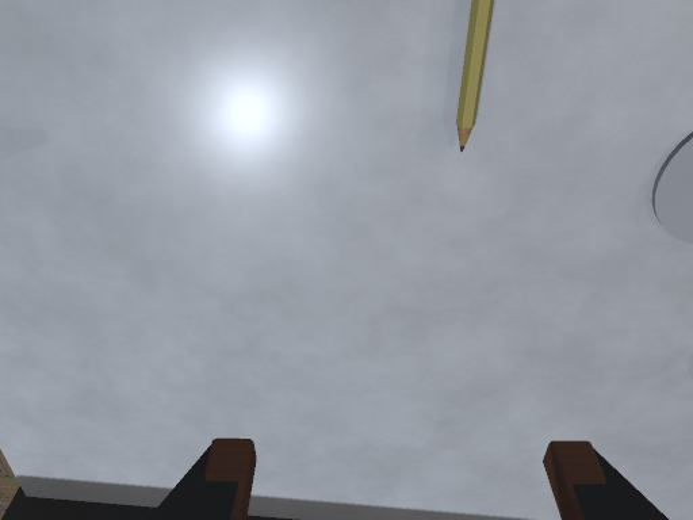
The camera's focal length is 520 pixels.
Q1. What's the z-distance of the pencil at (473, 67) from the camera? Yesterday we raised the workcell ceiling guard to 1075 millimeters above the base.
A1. 256 millimeters

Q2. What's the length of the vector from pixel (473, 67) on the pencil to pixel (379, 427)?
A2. 313 millimeters

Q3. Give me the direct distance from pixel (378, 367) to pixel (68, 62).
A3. 286 millimeters

